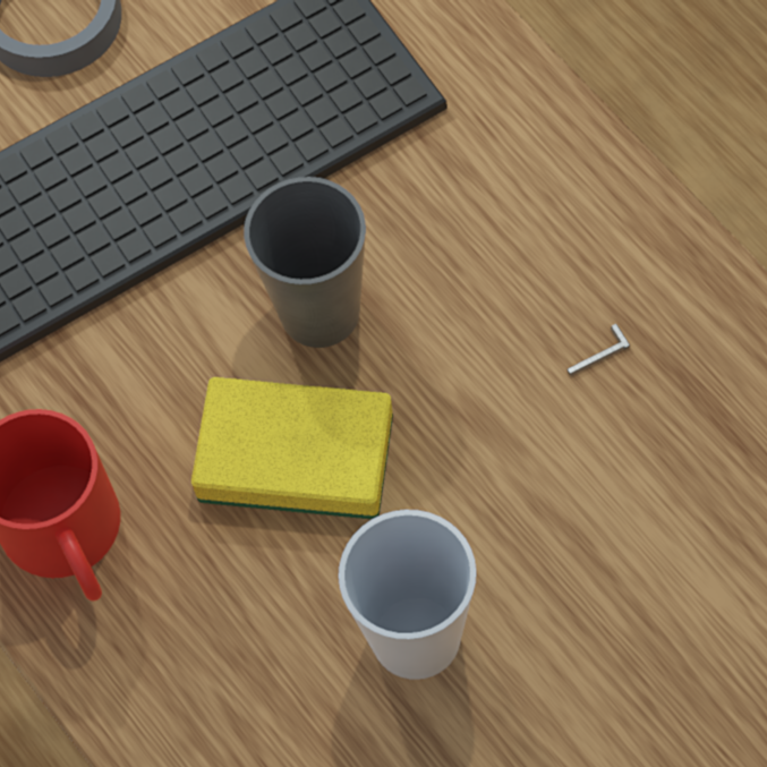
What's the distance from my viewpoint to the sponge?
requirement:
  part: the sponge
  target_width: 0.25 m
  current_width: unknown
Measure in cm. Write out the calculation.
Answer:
Real size ≈ 7.8 cm
Endpoints: (286, 510), (298, 386)
Apparent size = √((298 − 286)² + (510 − 386)²) = 125 px
Focal length ≈ 2250 px
Distance from the camera = focal length × real size / apparent size = 2250 × 7.8 / 125 = 140.4 cm
